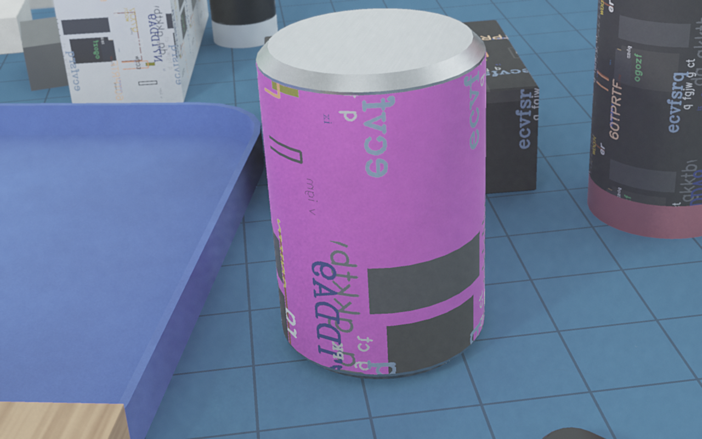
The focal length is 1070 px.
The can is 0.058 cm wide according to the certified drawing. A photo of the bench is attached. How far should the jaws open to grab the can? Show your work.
0.058 cm can't be right, so I'll go by the picture.
Depth: about 35.5 cm
Edge pixels: (269, 193), (485, 193)
Size in the image = 485 - 269 = 216 px
Physical size = depth * size in the image / focal length = 35.5 * 216 / 1070 = 7.2 cm
